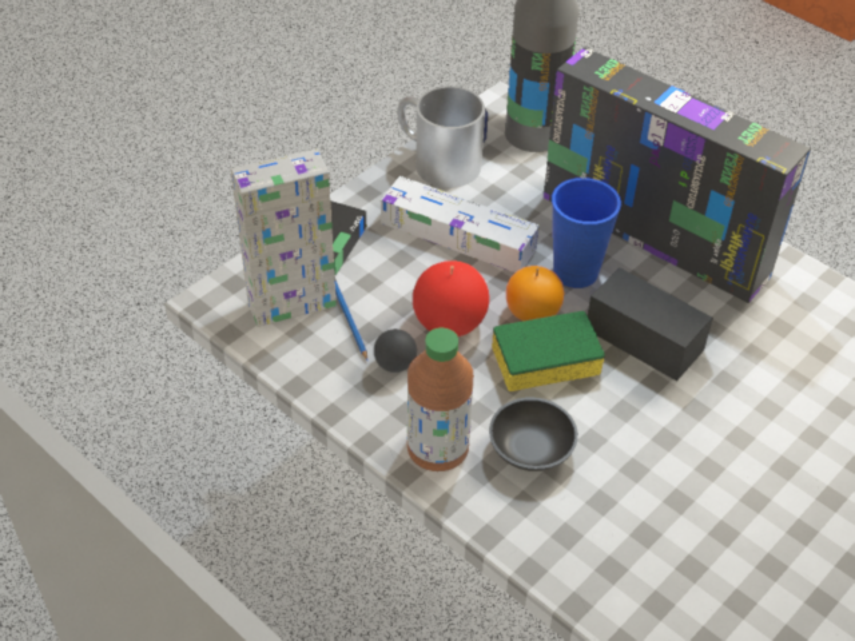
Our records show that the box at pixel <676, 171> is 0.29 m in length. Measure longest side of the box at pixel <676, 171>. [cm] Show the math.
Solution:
True size = 29.0 cm (your figure)
There's nothing to calculate: the length is 29.0 cm.
